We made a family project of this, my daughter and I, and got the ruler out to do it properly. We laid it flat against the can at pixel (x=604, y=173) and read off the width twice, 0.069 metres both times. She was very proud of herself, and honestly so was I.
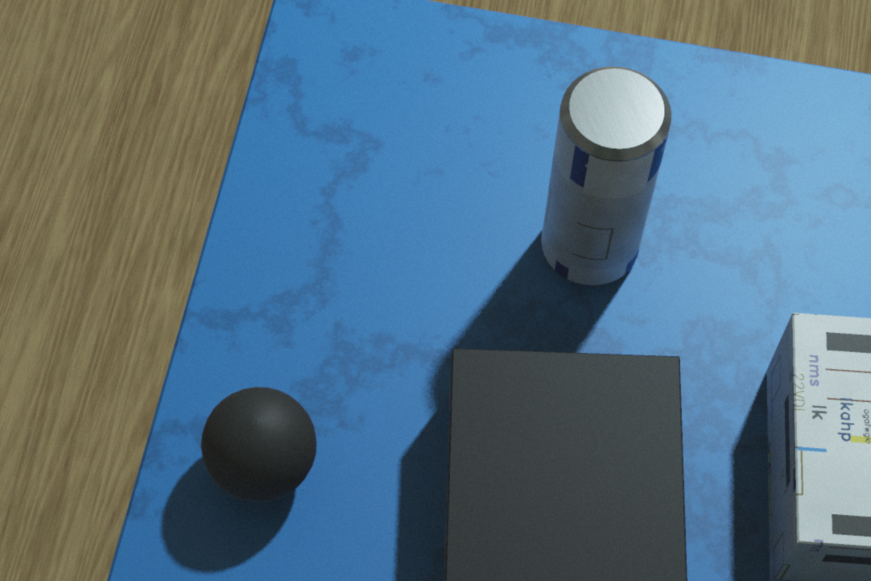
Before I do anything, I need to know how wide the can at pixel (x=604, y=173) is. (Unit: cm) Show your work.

Real span = 6.9 cm (your figure)
Answer: 6.9 cm
